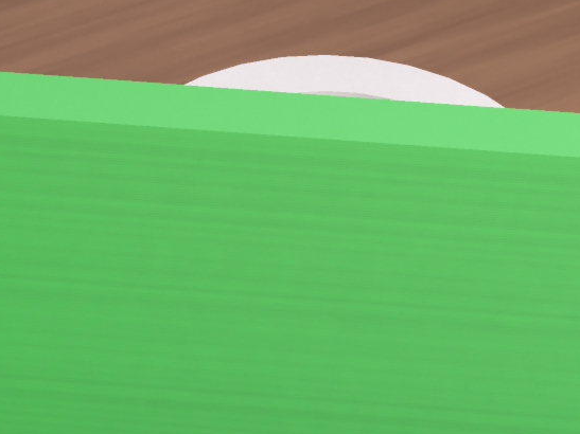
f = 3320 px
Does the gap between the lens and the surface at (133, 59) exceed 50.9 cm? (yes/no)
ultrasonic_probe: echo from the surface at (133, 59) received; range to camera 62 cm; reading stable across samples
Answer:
yes
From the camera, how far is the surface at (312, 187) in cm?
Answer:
45.7
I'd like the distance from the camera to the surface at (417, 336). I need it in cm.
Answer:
47.6
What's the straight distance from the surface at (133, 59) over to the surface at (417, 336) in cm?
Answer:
15.9
